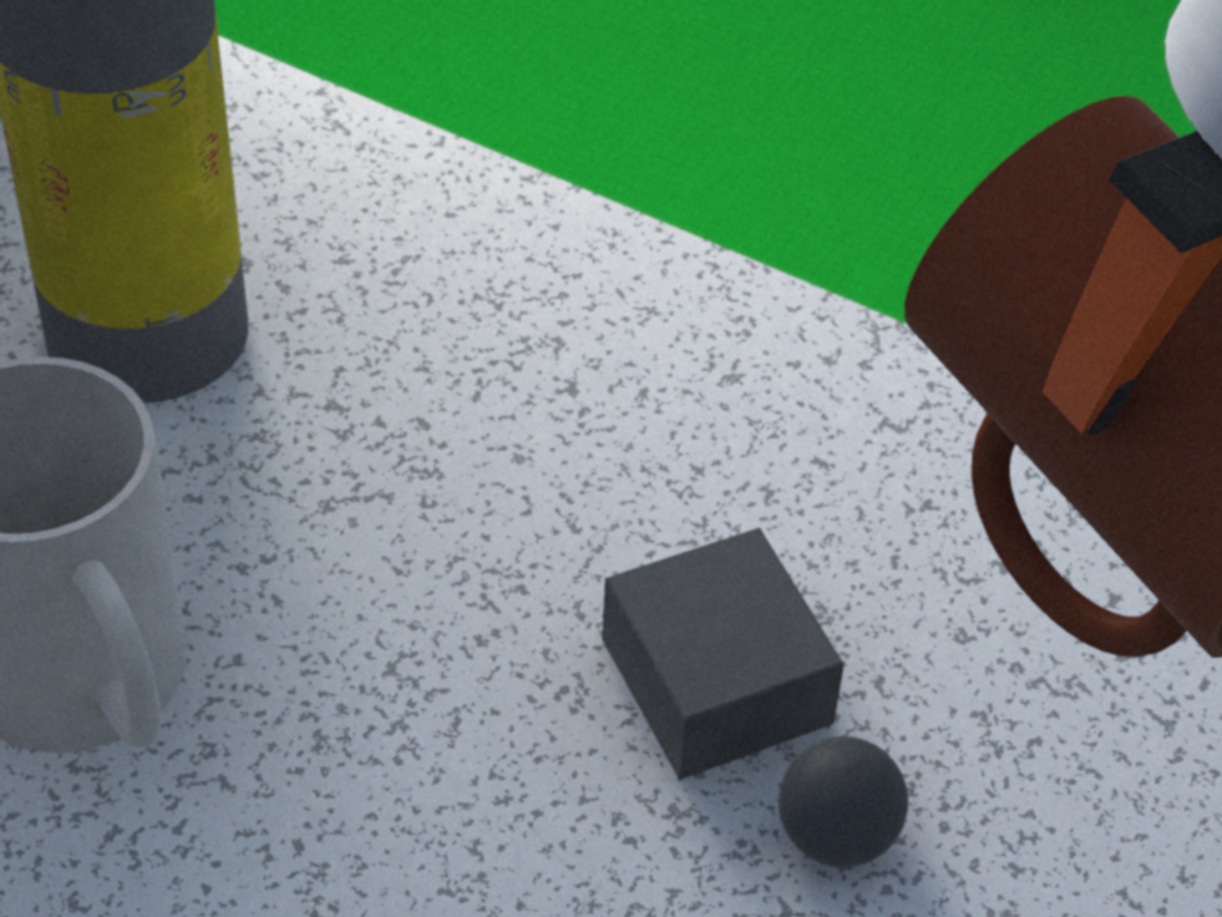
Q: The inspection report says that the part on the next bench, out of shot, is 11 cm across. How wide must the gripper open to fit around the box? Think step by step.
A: Depth ≈ 86.3 cm
Opposite edges: (627, 684), (813, 616)
Size in pixels = √((813 − 627)² + (684 − 616)²) = 198 px
Focal length ≈ 2540 px
Actual size = depth × size in pixels / focal length = 86.3 × 198 / 2540 = 6.7 cm
